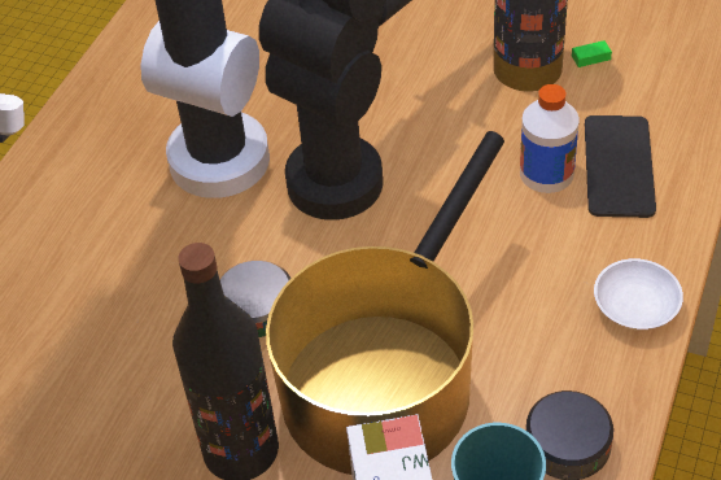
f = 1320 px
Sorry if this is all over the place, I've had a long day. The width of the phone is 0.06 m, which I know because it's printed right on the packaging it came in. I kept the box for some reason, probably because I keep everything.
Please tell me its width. 0.06 m wide.
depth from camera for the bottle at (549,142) 1.16 m from the camera.
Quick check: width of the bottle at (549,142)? 0.05 m
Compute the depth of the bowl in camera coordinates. 1.13 m from the camera.
